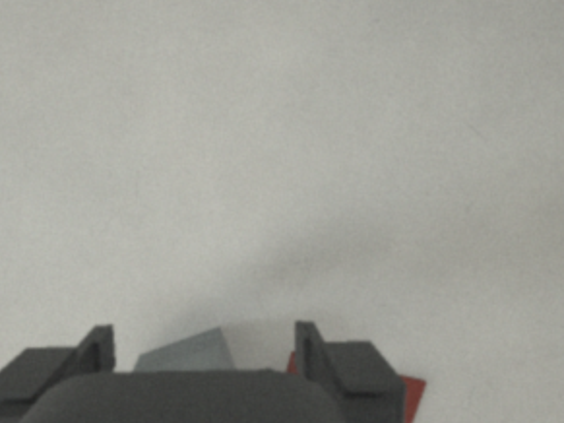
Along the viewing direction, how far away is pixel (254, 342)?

196 mm

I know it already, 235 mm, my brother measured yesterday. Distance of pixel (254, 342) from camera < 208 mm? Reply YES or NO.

NO

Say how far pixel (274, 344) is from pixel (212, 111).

131 mm

